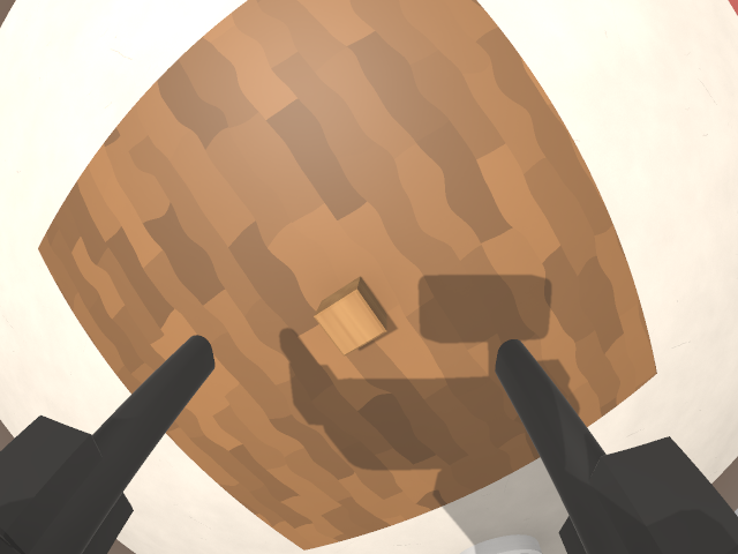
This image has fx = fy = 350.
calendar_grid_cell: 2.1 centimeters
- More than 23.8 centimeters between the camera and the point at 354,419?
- no
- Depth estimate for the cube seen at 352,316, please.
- 15.5 centimeters
